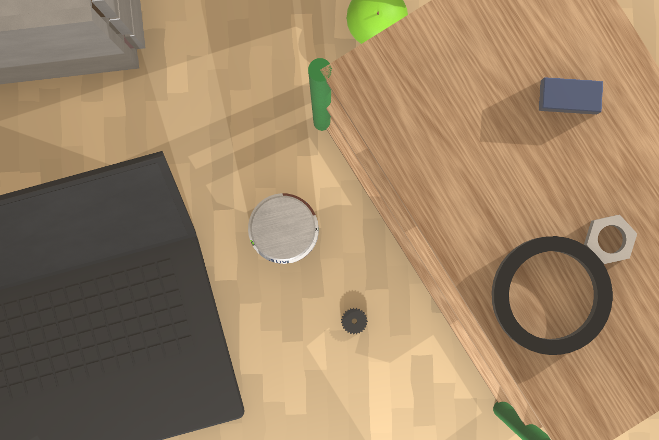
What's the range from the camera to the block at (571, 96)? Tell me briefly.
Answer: 1.6 m, roughly.
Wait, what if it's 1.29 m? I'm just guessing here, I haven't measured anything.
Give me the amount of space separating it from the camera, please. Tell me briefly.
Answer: Looks like 1.6 m.
